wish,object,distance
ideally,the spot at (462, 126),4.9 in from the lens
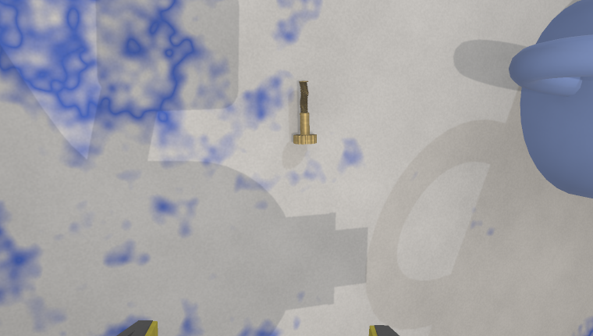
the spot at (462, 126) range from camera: 6.2 in.
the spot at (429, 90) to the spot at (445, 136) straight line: 0.7 in.
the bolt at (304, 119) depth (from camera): 5.2 in.
